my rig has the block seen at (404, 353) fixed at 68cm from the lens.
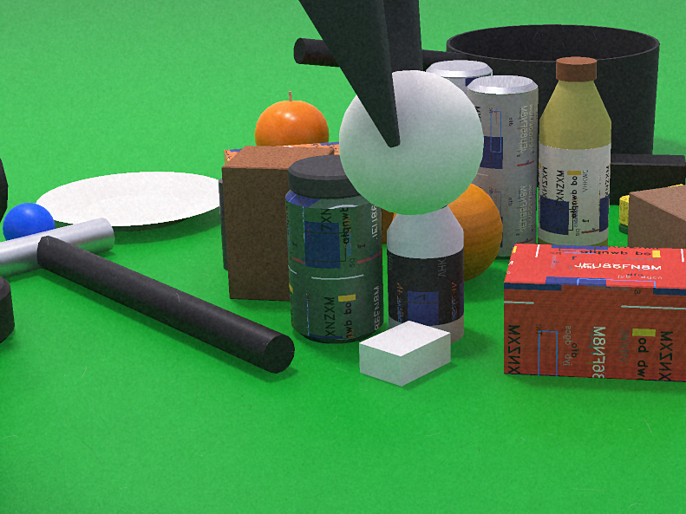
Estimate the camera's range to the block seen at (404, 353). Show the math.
Distance from the camera ≈ 68.0 cm, as given
There's nothing to calculate: the depth is 68.0 cm.
